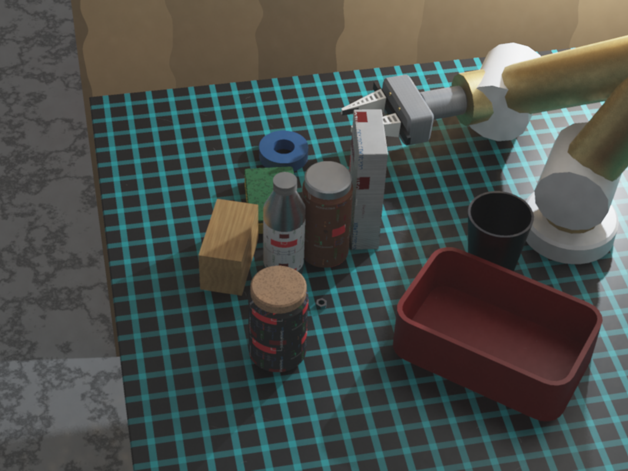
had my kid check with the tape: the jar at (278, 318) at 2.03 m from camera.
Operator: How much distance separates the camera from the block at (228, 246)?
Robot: 2.21 m
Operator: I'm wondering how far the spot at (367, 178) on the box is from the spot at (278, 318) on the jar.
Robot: 0.33 m
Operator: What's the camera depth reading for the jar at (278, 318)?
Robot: 2.03 m
